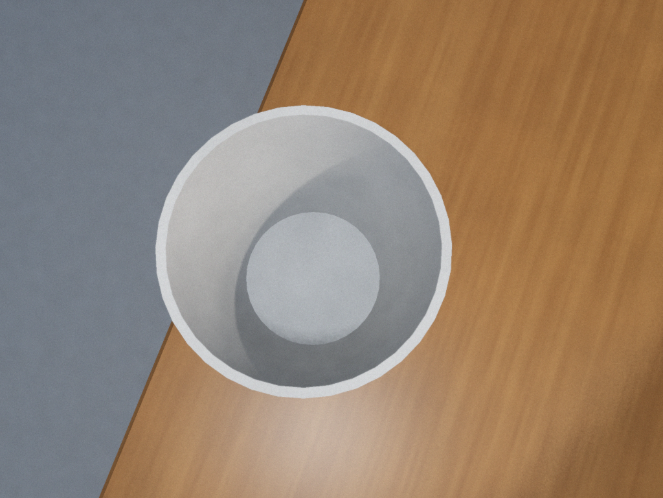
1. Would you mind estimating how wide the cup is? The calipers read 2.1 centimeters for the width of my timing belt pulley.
Maybe 8.9 centimeters.
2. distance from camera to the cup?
Around 26.8 centimeters.
